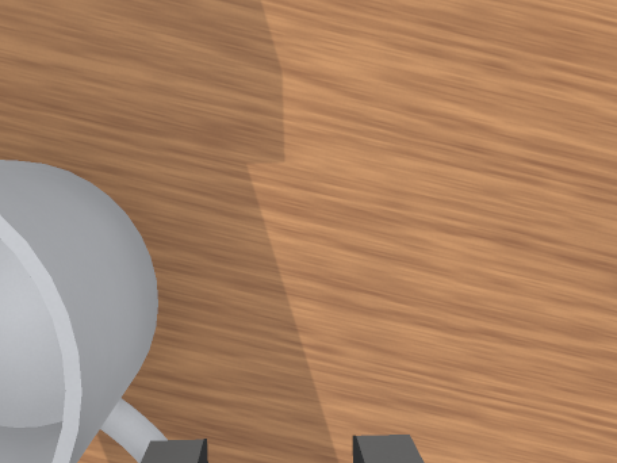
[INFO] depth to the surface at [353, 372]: 9 inches
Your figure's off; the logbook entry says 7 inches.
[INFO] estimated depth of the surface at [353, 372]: 7 inches
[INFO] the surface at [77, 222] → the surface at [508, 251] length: 4 inches
